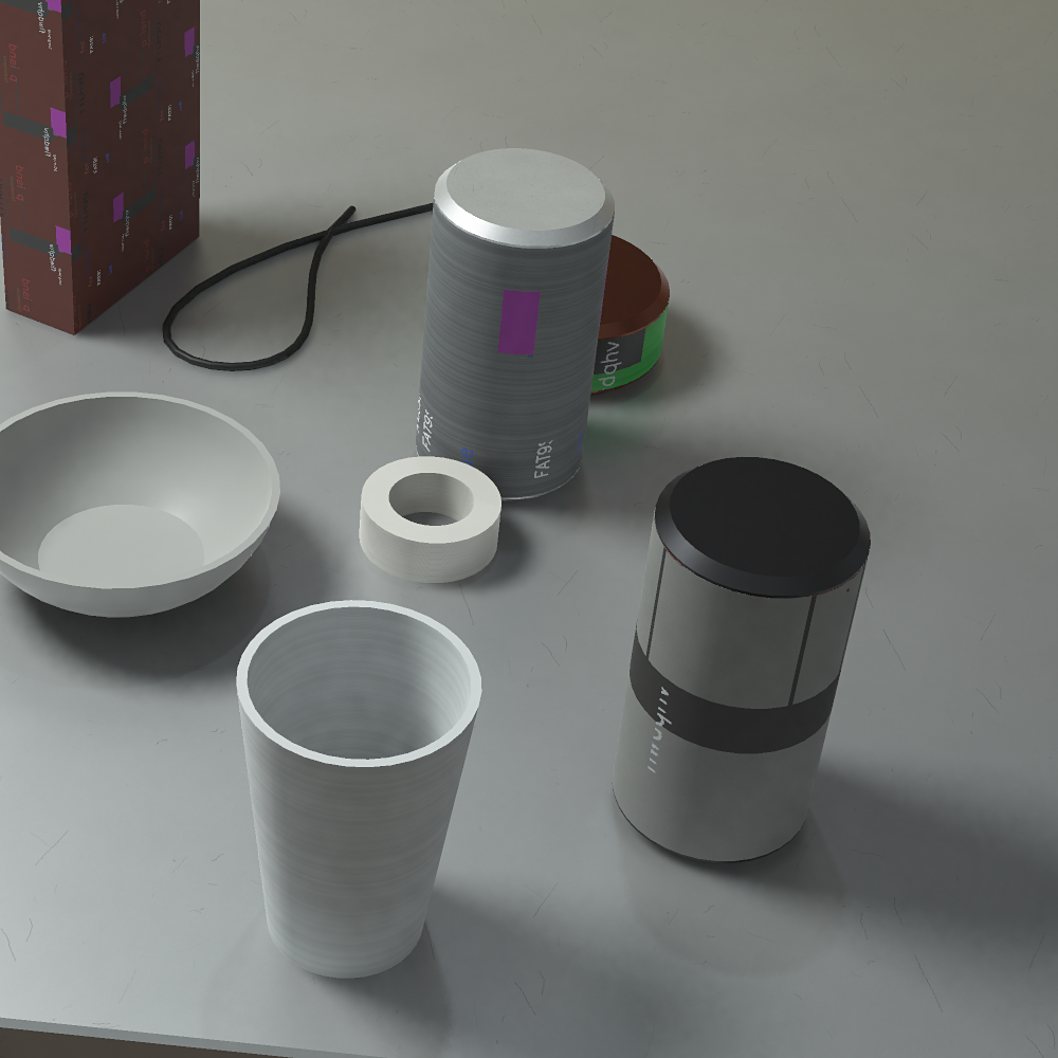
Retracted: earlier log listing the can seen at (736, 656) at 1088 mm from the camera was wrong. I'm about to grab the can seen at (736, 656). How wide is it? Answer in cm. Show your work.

Depth ≈ 70.9 cm
Edges: (635, 636), (837, 684)
Size in the image = sqrt((837 - 635)^2 + (684 - 636)^2) = 208 px
Focal length ≈ 2280 px
Physical size = depth * size in the image / focal length = 70.9 * 208 / 2280 = 6.5 cm
